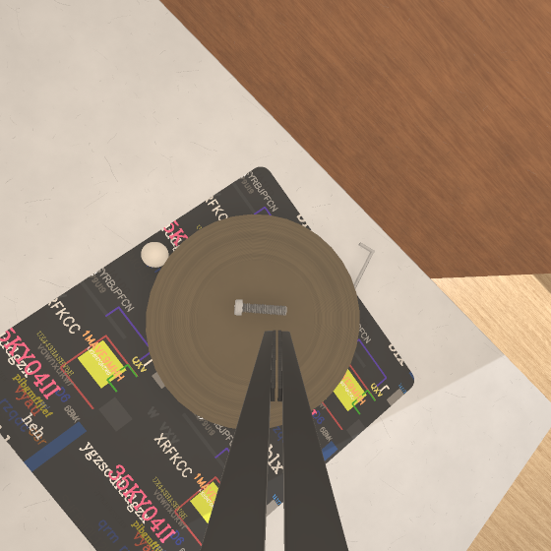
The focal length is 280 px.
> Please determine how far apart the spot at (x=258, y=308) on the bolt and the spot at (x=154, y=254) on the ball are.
Just about 13 centimetres.
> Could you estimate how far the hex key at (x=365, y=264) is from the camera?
Approximately 37.4 centimetres.
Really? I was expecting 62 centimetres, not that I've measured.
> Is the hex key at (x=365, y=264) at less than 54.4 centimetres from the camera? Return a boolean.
True
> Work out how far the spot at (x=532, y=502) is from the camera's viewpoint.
It's 120.2 centimetres away.
